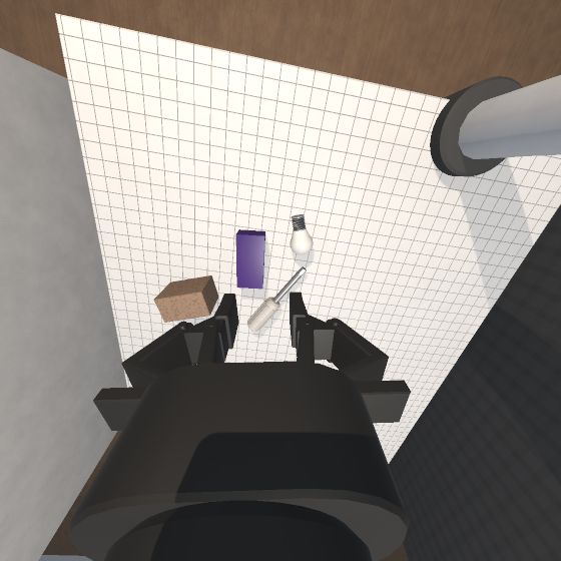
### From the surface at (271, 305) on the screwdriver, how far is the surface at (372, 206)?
18.8 cm.

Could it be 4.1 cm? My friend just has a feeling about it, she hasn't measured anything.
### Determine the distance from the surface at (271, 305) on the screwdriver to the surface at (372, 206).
18.8 cm.

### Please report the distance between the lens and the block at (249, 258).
28.8 cm.

